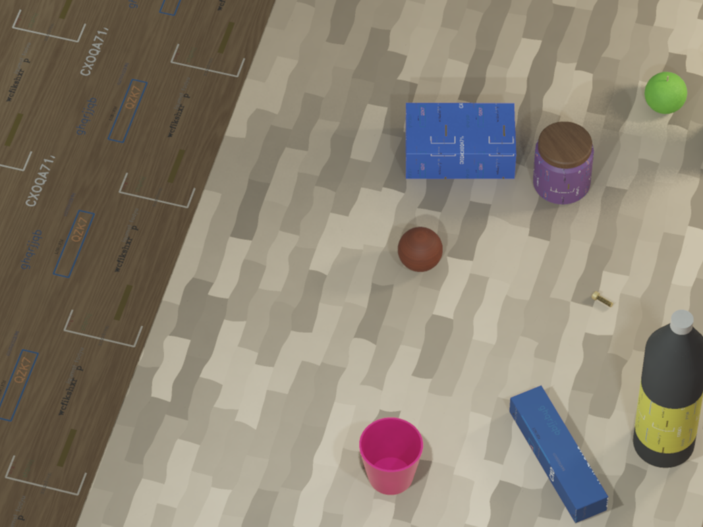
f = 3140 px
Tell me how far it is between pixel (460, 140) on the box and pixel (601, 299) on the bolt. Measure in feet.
1.1 ft
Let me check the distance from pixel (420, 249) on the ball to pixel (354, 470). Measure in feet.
1.2 ft
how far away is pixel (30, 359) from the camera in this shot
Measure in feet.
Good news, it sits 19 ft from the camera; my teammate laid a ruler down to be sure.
19 ft
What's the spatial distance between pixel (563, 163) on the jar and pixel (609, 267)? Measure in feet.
0.6 ft
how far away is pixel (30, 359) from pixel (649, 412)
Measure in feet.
4.9 ft
